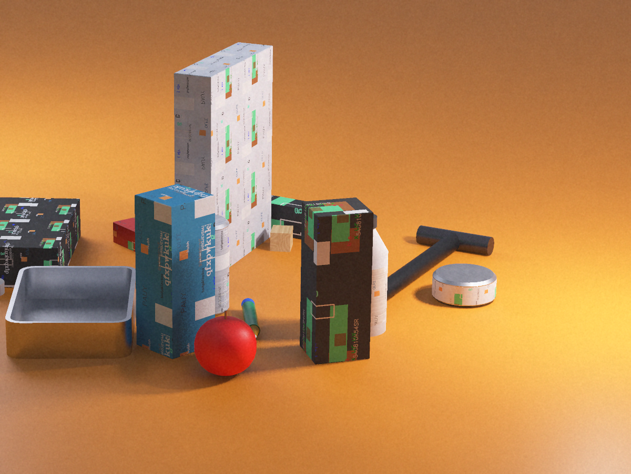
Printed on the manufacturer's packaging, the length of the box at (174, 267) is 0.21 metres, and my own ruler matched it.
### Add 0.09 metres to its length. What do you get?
0.3 metres.

